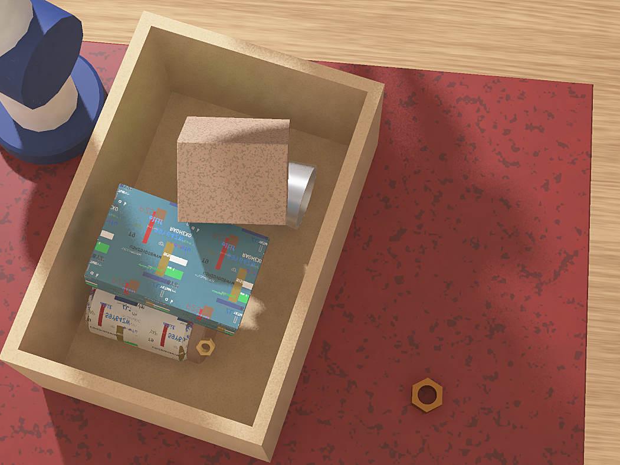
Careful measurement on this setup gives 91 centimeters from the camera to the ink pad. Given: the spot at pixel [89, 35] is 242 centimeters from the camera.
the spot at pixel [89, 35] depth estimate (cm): 242
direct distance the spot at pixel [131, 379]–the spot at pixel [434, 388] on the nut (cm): 33
